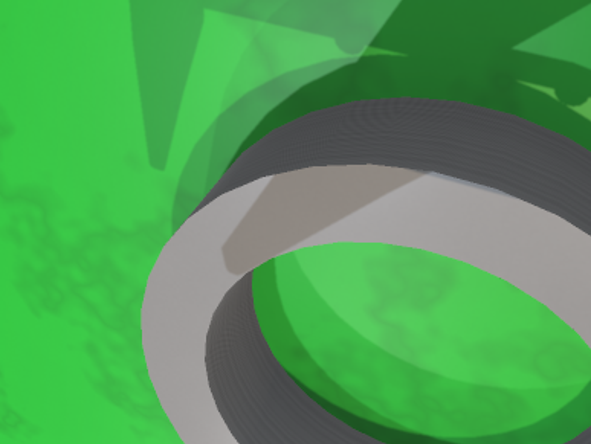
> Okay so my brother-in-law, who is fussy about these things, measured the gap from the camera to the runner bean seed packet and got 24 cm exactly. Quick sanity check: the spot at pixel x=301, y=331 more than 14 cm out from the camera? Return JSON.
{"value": true}
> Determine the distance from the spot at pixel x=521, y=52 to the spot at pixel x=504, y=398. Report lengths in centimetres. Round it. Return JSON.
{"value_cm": 8}
